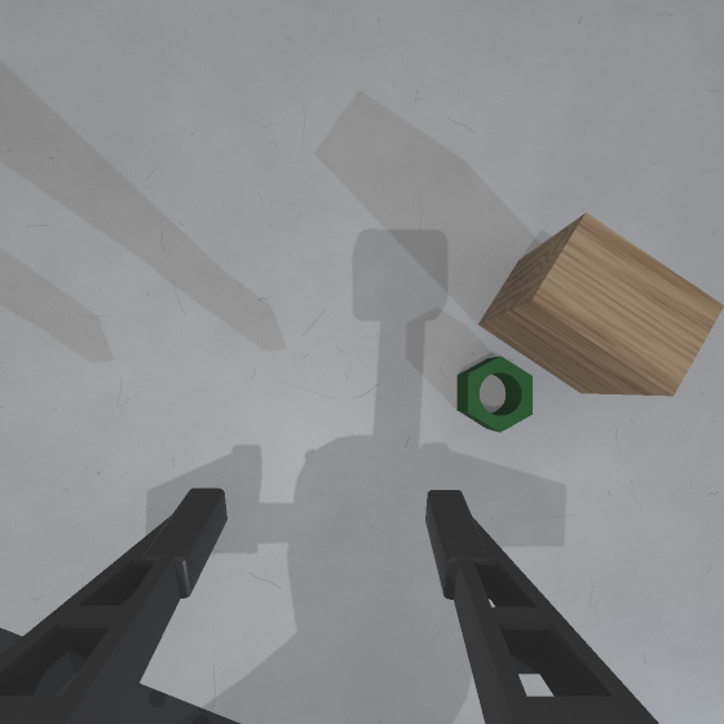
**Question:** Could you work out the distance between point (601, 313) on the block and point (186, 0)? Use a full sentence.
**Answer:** A straight line from point (601, 313) on the block to point (186, 0) would be 8.3 inches long.

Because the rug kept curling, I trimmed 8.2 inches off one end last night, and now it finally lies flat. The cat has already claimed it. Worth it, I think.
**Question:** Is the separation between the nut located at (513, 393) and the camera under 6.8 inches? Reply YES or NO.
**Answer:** YES

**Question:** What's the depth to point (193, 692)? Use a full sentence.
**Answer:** Point (193, 692) has a depth from the camera of 5.5 inches.

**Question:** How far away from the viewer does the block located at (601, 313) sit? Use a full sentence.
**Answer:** The camera sees the block located at (601, 313) at a depth of 4.5 inches.

